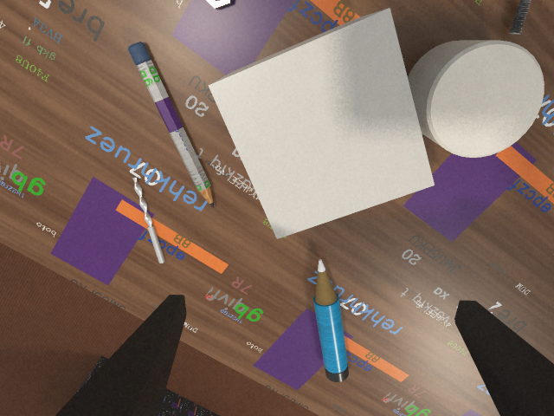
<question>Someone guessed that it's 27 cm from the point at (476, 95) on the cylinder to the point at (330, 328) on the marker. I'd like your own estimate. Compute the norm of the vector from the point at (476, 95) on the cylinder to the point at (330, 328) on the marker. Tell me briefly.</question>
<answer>15.1 cm</answer>
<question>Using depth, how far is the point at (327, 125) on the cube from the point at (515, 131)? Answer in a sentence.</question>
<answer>That's roughly 8.7 cm.</answer>
